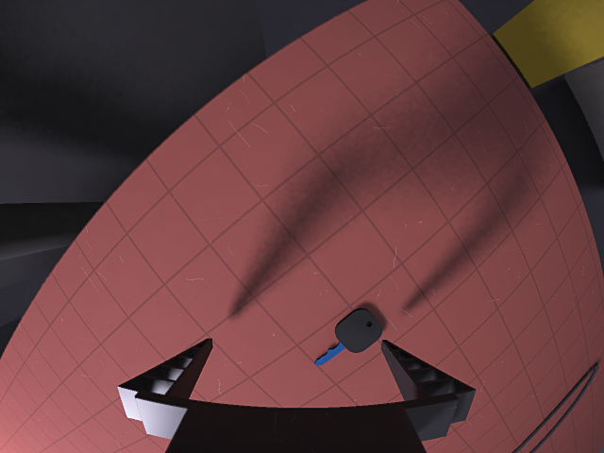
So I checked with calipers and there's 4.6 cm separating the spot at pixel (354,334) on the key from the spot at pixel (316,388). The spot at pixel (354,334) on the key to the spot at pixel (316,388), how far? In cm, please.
4.6 cm
